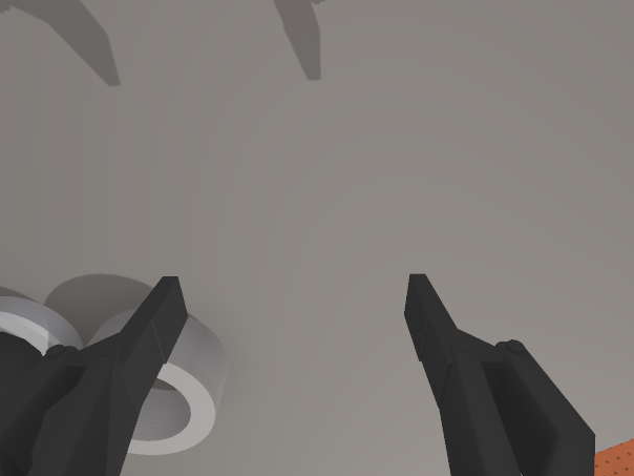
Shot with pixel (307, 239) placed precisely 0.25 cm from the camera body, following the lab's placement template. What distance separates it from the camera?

About 0.25 metres, going by the photo. Is 0.25 cm a typo?

